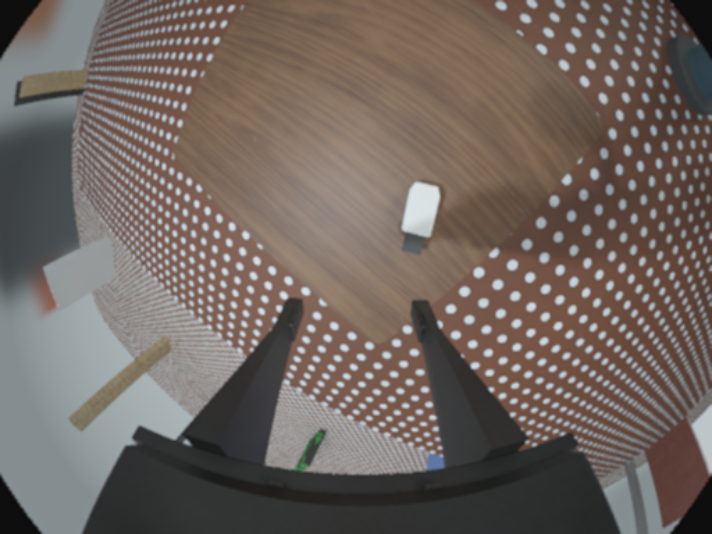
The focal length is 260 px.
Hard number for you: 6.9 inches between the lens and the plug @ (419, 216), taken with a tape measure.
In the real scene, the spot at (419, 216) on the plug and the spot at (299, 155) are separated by 4.4 inches, point to point.
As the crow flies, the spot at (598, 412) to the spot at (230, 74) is 23.9 inches.
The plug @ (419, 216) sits 6.9 inches from the camera.
